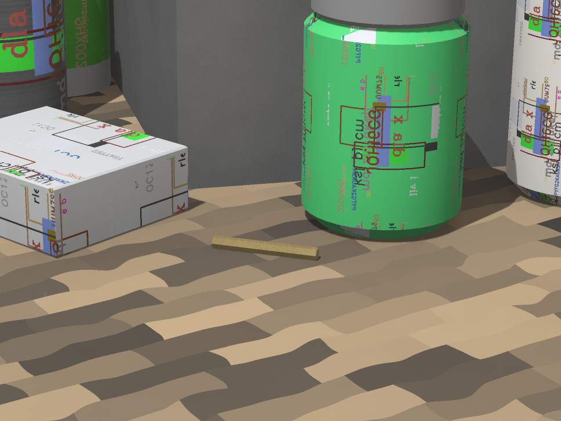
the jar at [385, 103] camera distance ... 591 millimeters
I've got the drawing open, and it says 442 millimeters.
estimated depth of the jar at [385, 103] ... 442 millimeters
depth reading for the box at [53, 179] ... 444 millimeters
